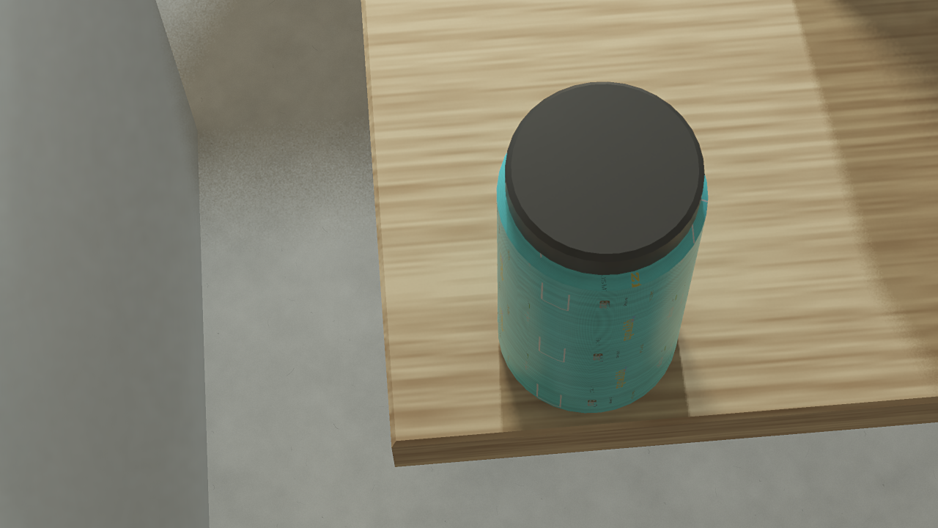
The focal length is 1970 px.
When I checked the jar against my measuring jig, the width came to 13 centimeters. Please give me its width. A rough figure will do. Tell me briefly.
It's 13 centimeters, as stated.
